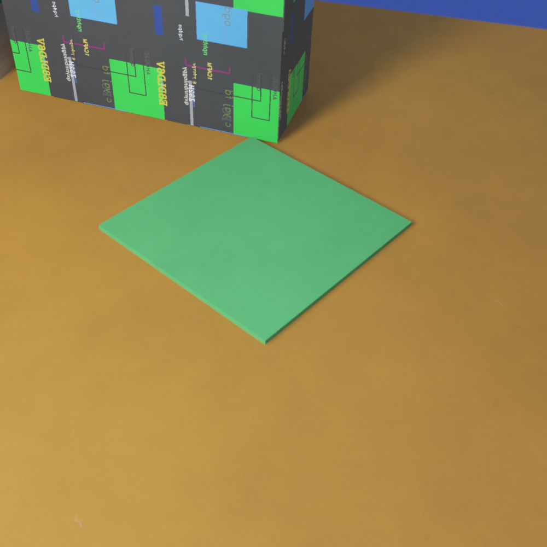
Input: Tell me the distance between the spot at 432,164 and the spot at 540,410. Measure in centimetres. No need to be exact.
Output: 16 centimeters.
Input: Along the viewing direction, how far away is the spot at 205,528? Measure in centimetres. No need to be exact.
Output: 25 centimeters.
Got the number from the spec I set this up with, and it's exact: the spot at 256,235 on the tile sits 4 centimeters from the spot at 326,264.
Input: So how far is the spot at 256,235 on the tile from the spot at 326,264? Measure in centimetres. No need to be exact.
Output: 4 centimeters.
